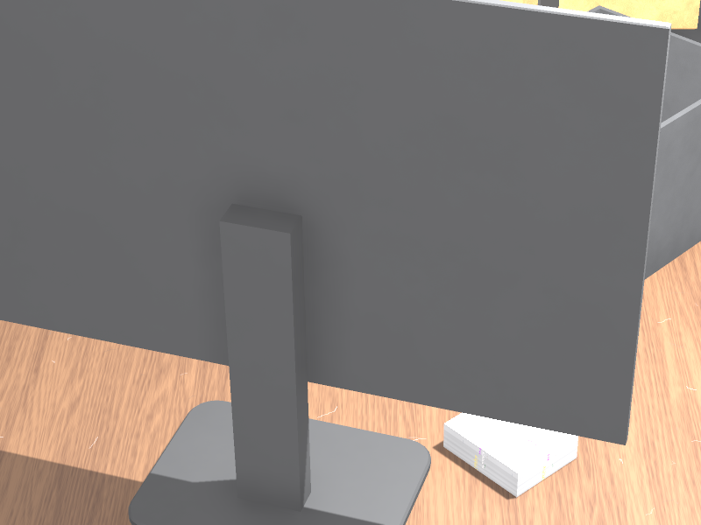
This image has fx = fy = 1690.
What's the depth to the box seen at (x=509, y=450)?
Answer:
1.4 m
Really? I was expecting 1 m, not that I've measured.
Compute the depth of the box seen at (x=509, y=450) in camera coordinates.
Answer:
1.4 m
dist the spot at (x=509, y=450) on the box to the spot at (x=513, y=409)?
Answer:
0.14 m
